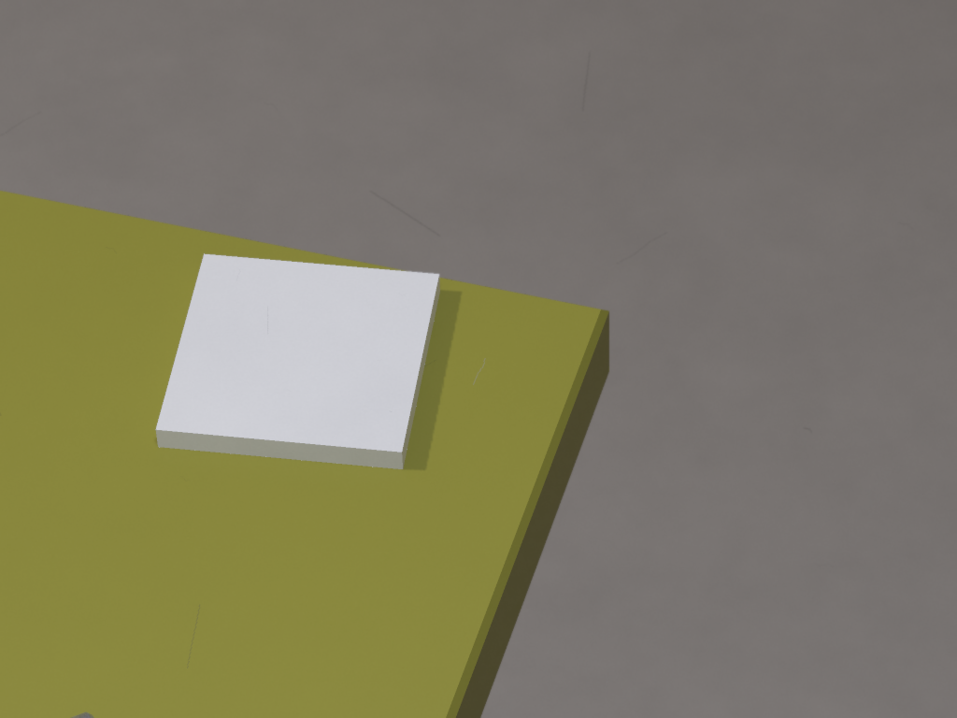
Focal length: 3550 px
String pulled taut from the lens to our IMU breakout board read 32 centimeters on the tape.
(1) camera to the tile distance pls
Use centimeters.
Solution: 100.1 centimeters
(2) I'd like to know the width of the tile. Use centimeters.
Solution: 7 centimeters
